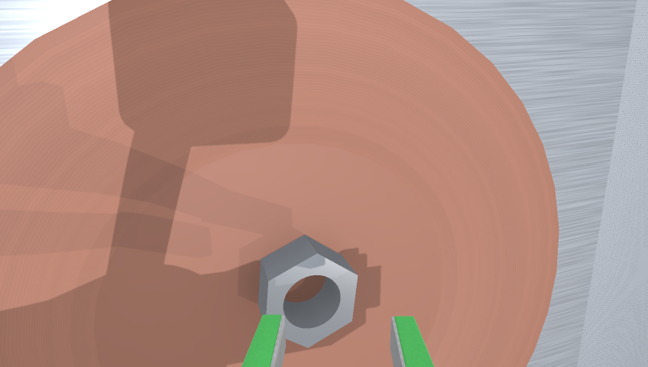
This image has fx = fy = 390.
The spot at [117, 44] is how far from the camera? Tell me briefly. It's 10.3 cm away.
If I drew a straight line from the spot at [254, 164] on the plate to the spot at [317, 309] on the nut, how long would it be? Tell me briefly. Roughly 6 cm in a straight line.
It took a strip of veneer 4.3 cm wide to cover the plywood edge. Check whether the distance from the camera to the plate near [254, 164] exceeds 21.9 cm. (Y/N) N.
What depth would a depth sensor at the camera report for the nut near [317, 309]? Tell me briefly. The camera is 14.7 cm from the nut near [317, 309].
